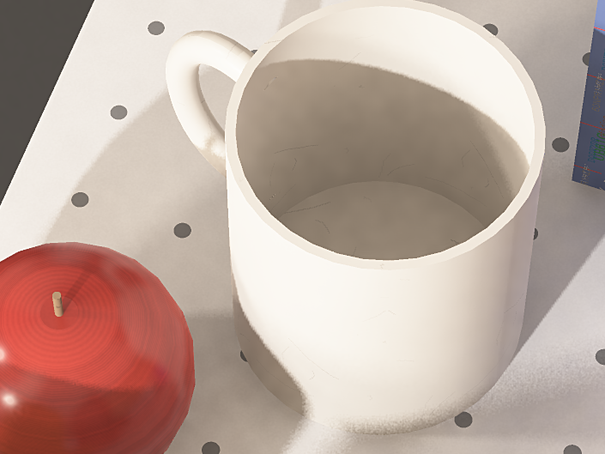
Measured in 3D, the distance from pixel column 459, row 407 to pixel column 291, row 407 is 5.1 centimeters.
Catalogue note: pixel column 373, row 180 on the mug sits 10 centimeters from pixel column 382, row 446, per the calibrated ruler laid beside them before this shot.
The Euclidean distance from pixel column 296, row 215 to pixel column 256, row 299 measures 8 centimeters.
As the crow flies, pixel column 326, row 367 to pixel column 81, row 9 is 95.9 centimeters.
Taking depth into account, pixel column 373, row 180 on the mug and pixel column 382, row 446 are 10 centimeters apart.
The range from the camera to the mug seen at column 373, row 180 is 105.5 centimeters.
